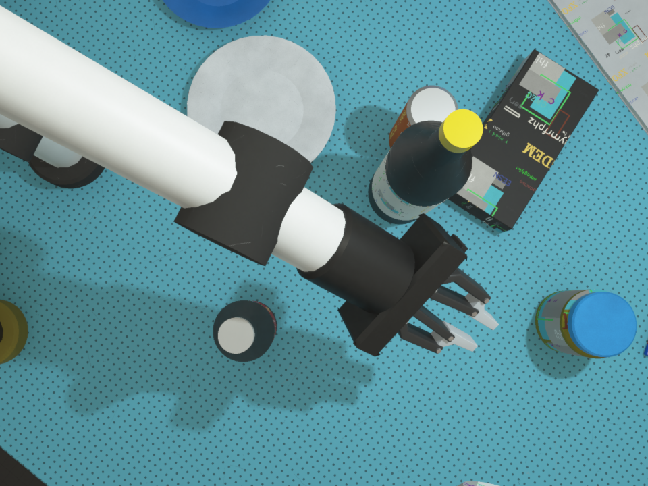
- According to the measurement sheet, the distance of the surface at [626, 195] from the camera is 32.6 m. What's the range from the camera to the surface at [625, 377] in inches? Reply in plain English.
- I'd estimate 31.8 inches.
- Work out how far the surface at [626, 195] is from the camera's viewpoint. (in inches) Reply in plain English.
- Roughly 32.6 inches. The 32.6 m figure must have the wrong number or unit.
